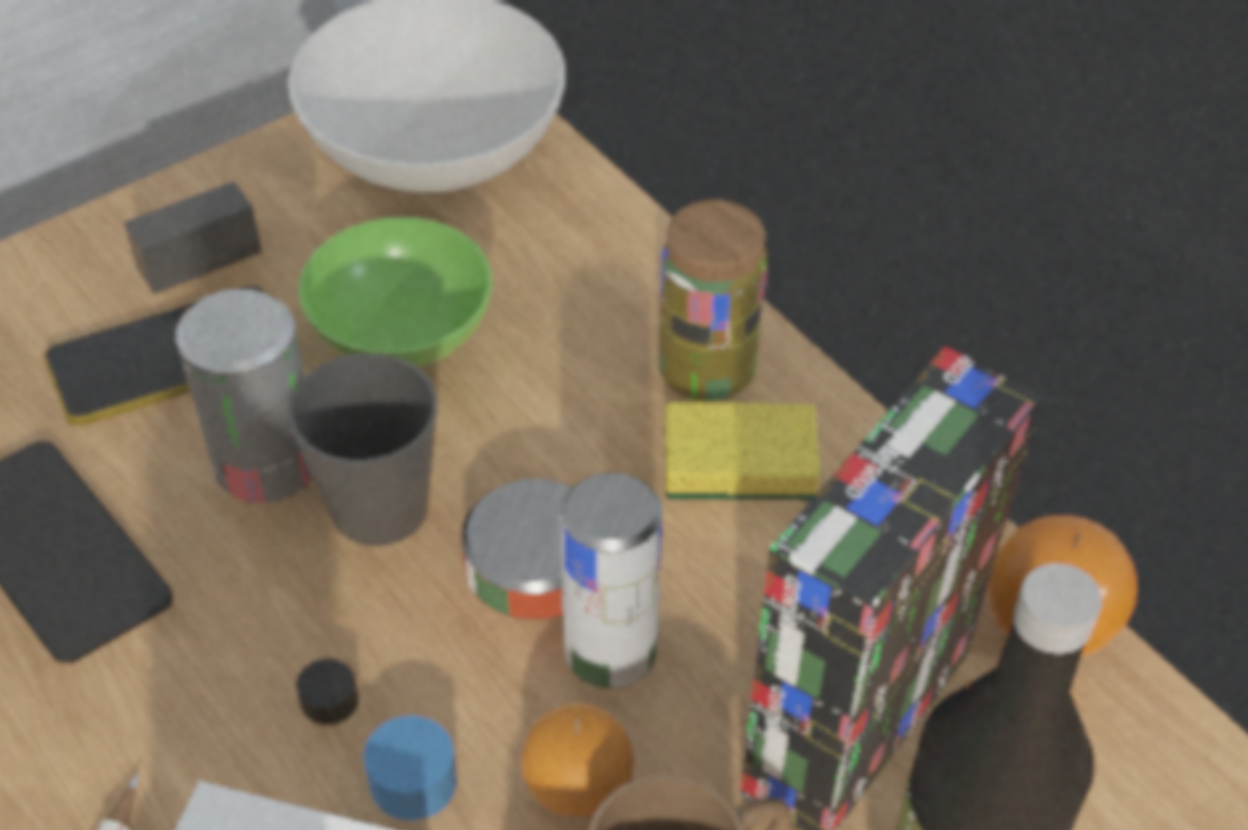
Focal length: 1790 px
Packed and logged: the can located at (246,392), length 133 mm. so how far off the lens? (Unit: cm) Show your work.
True size = 13.3 cm (your figure)
Edges: (225, 291), (276, 497)
Size in pixels = sqrt((276 - 225)^2 + (497 - 291)^2) = 212 px
Distance from the camera = focal length * true size / size in pixels = 1790 * 13.3 / 212 = 112.3 cm
